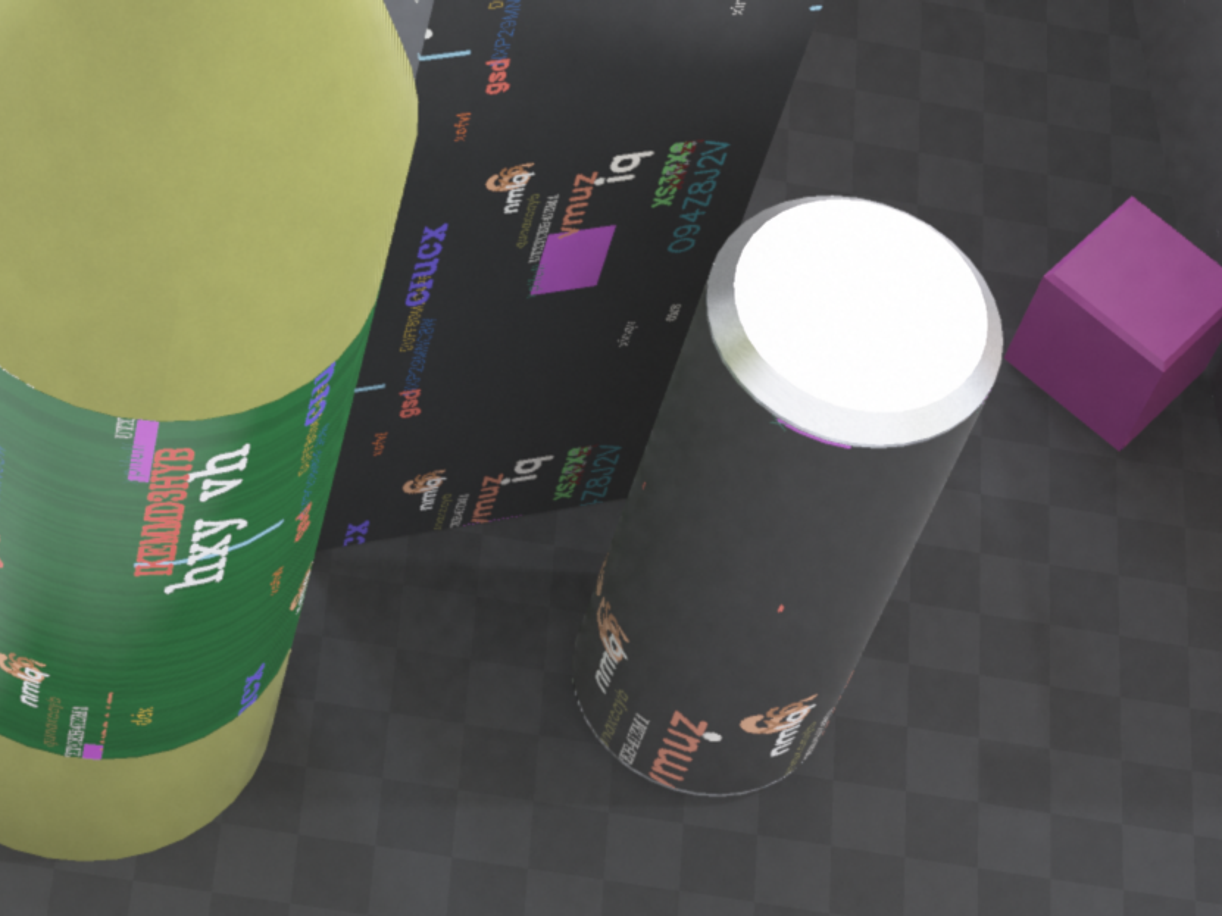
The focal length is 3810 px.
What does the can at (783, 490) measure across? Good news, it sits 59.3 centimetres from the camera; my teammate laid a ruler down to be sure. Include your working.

Depth = 59.3 cm (from the question)
Opposite edges: (646, 449), (913, 546)
Apparent span = sqrt((913 - 646)^2 + (546 - 449)^2) = 284 px
Physical span = depth * apparent span / focal length = 59.3 * 284 / 3810 = 4.4 cm
